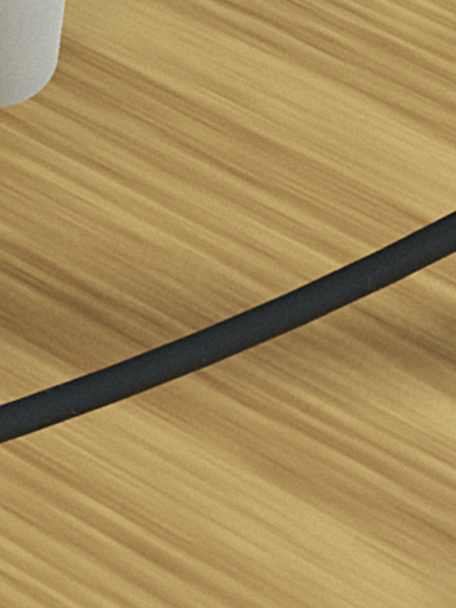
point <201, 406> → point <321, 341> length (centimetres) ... 4.5
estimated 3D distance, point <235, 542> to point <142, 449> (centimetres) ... 4
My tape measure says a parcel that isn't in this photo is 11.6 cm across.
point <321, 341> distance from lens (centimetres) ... 50.7
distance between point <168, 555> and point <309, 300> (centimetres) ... 16.7
